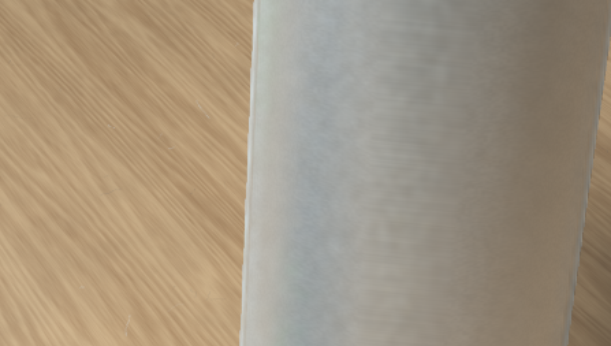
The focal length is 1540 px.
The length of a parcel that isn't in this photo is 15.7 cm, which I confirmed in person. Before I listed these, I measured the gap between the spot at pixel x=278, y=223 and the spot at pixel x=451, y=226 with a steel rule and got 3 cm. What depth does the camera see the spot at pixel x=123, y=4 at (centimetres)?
~80.7 cm
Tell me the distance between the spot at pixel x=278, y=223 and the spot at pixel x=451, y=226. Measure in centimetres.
3 cm
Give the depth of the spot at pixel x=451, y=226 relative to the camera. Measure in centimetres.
~23.4 cm
